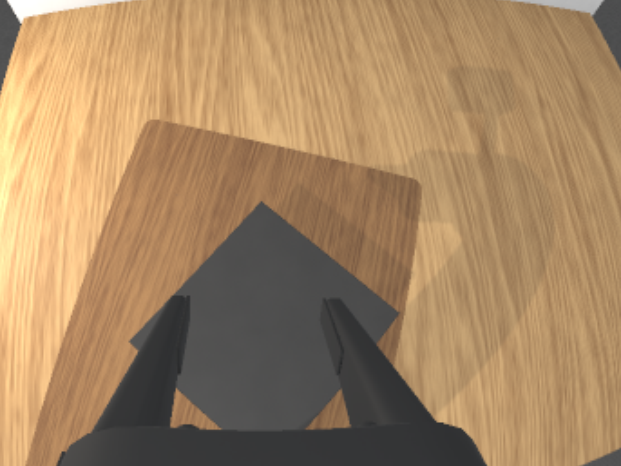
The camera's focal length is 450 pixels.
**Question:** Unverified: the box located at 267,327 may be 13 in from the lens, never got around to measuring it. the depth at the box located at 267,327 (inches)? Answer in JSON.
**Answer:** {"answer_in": 14.5}

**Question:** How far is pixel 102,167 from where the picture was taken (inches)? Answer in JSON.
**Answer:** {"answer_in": 19.6}

